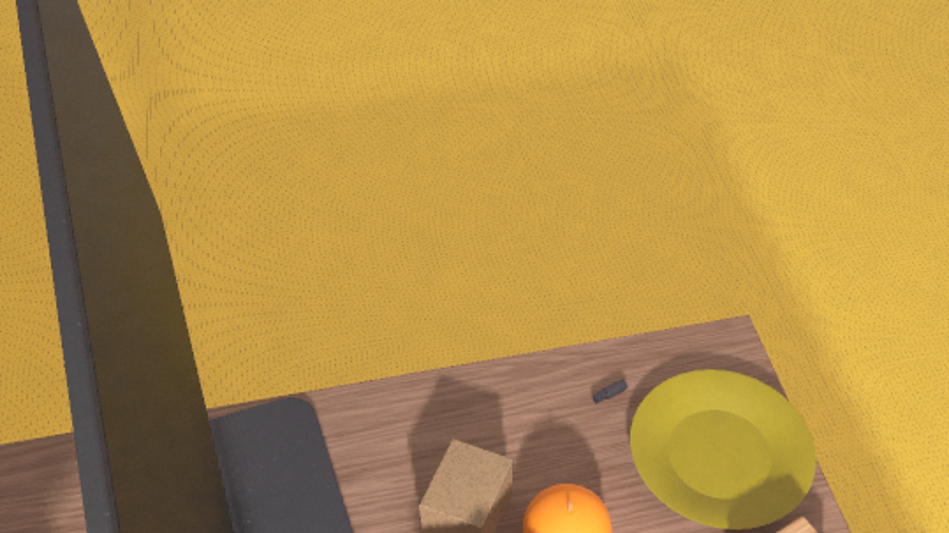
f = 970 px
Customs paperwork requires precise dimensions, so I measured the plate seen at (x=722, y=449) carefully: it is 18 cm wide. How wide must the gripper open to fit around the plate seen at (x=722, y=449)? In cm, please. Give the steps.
Real size ≈ 18.0 cm (given)
No estimate is needed, so the answer is 18.0 cm.
